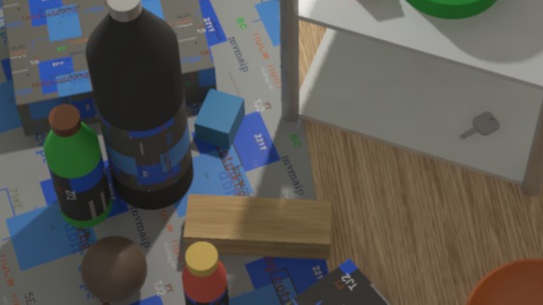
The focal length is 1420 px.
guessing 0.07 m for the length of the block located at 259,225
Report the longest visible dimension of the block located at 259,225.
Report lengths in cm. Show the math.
Distance from the camera ≈ 144.9 cm
Edges: (186, 223), (330, 230)
Span in pixels = √((330 − 186)² + (230 − 223)²) = 144 px
Physical span = distance from the camera × span in pixels ÷ focal length = 144.9 × 144 ÷ 1420 = 14.7 cm
